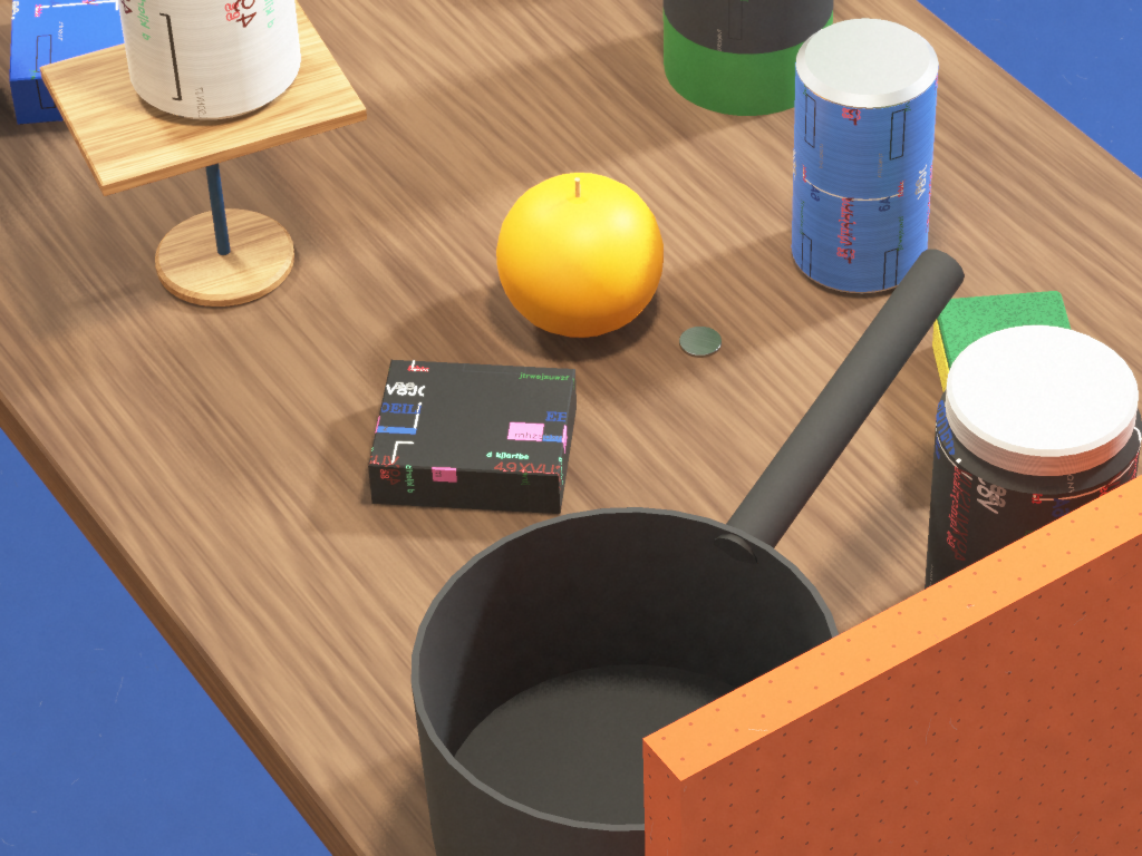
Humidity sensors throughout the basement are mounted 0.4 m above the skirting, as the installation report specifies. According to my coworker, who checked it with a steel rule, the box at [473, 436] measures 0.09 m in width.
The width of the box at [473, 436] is 0.09 m.
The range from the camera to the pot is 1.39 m.
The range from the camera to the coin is 1.55 m.
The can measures 0.07 m across.
